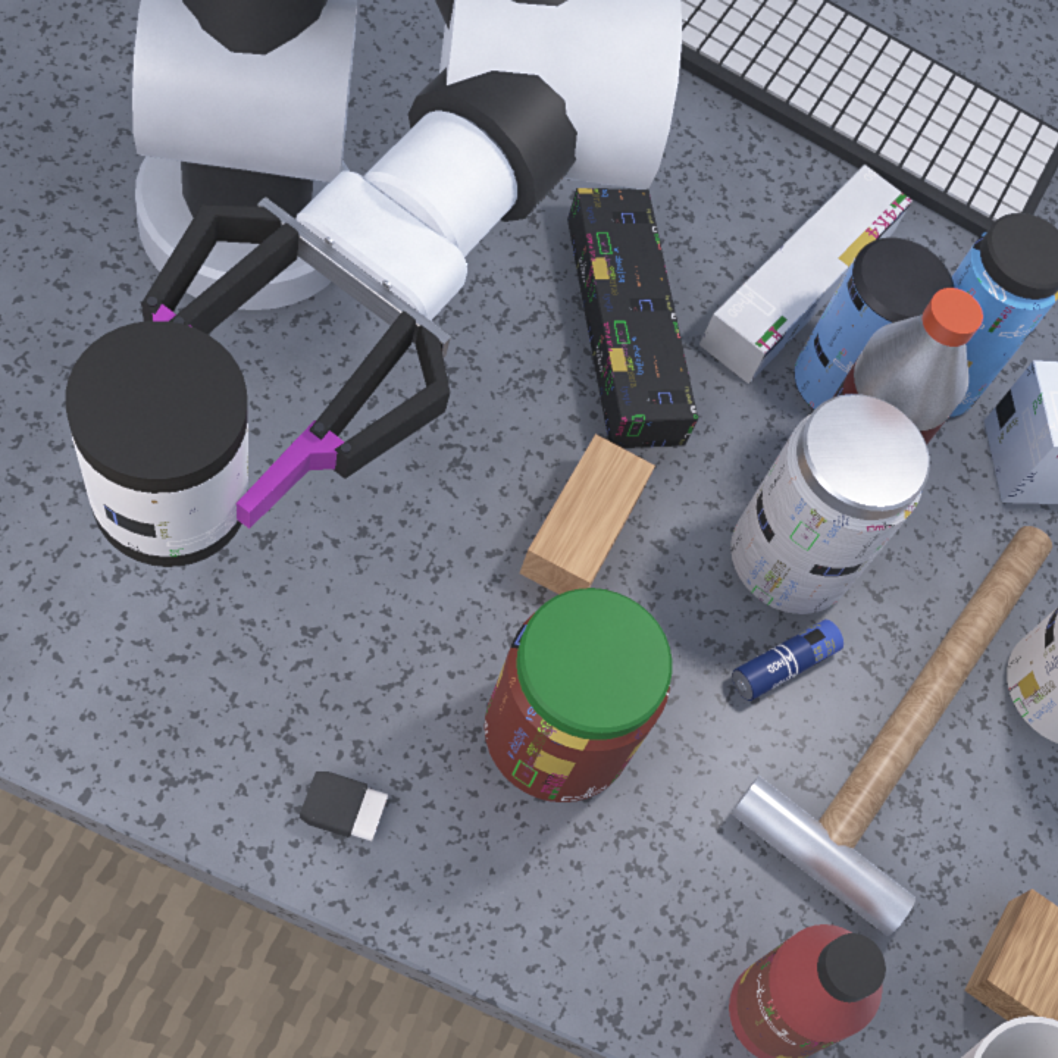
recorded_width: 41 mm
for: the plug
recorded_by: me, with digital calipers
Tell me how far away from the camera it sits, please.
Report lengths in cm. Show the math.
Actual span: about 4.1 cm (as stated)
Opposite edges: (307, 794), (380, 818)
Span in pixels = sqrt((380 - 307)^2 + (818 - 794)^2) = 77 px
Focal length: about 1530 px
Depth = focal length * actual span / span in pixels = 1530 * 4.1 / 77 = 81.5 cm
